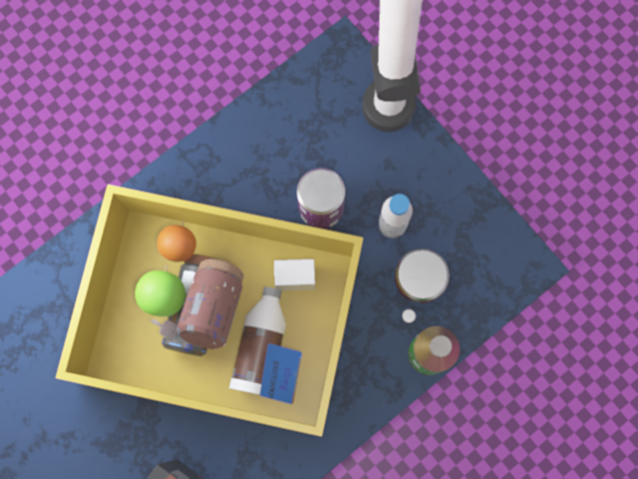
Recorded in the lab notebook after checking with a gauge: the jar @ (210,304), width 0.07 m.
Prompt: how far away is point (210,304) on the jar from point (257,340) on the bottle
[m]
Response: 0.11 m.

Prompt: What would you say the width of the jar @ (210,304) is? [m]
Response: 0.07 m.

